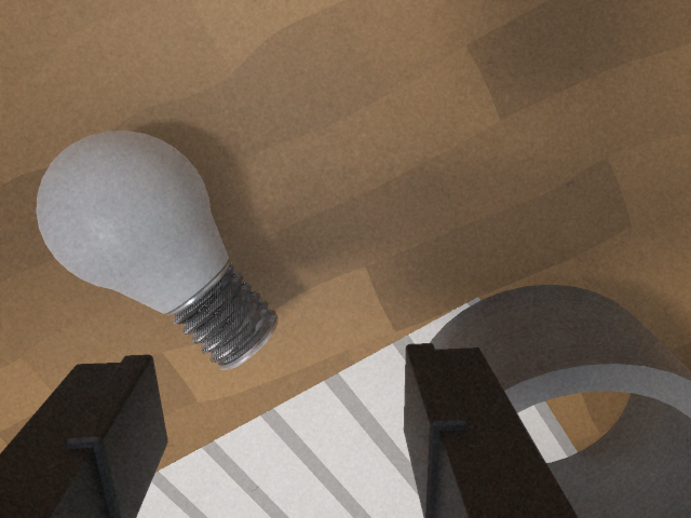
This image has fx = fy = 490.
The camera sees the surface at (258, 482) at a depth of 21.6 centimetres.
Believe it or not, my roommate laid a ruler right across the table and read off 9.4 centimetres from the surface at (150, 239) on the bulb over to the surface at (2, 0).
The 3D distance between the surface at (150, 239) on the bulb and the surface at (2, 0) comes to 9.4 centimetres.
